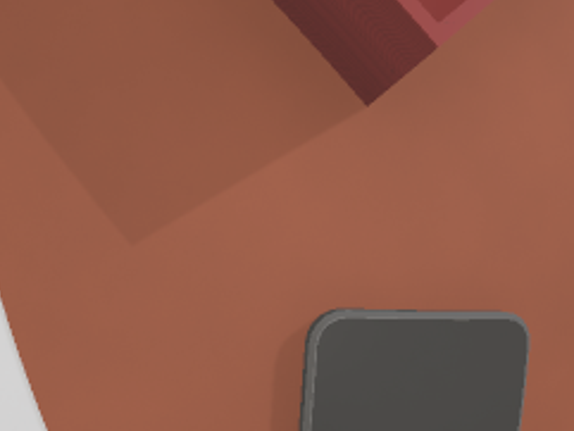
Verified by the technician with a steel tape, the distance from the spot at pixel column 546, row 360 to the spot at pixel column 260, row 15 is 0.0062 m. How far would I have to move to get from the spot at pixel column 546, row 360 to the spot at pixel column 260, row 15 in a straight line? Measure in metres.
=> That 0.0062 m doesn't fit this picture. I'd estimate 0.141 m.
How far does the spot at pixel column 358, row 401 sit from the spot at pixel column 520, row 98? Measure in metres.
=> I get 0.108 m.
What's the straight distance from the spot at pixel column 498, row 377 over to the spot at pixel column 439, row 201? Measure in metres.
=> About 0.056 m.
